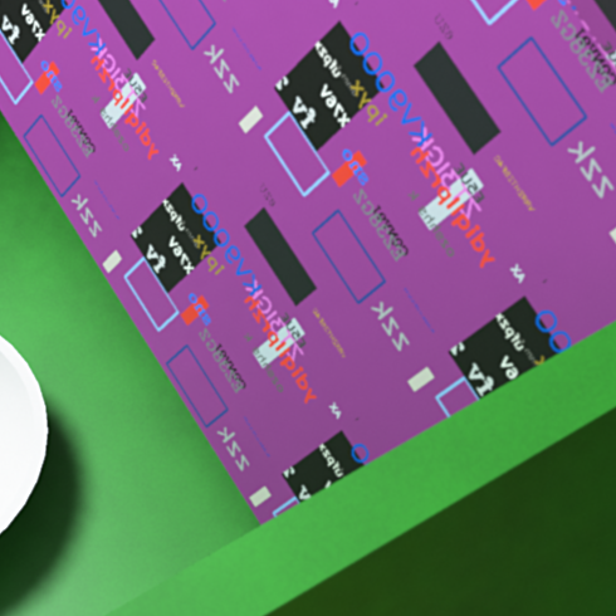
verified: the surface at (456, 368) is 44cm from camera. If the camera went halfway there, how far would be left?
22cm

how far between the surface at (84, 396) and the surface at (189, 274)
about 11.8cm

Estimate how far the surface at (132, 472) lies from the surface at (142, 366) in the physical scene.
about 3.8cm

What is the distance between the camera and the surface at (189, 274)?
about 49.3cm

